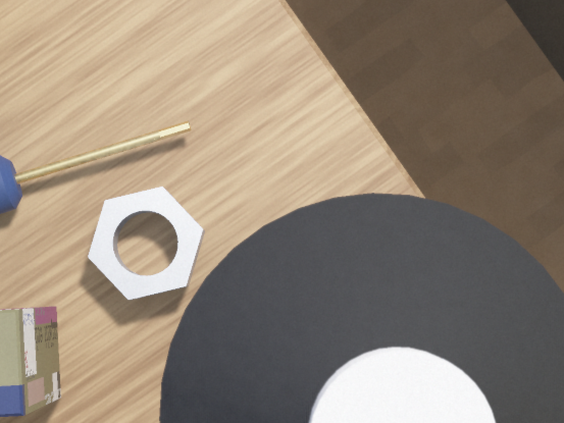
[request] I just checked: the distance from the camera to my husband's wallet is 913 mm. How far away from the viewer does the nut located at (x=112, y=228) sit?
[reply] 600 mm.
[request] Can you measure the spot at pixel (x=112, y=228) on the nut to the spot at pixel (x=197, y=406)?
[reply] 237 mm.
